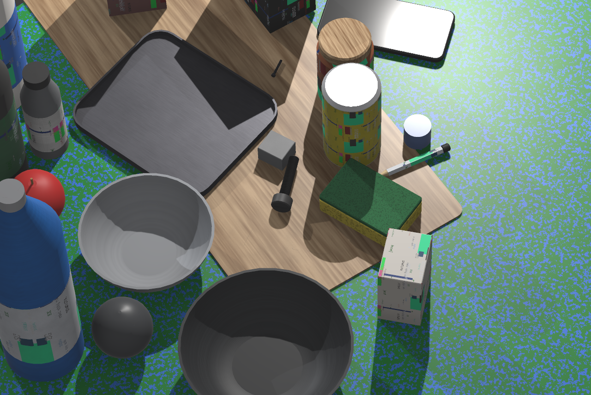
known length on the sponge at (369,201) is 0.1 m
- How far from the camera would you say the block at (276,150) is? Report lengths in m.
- 2.7 m
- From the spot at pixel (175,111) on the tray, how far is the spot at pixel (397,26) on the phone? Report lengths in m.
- 0.3 m
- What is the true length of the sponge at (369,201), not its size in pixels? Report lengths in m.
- 0.1 m
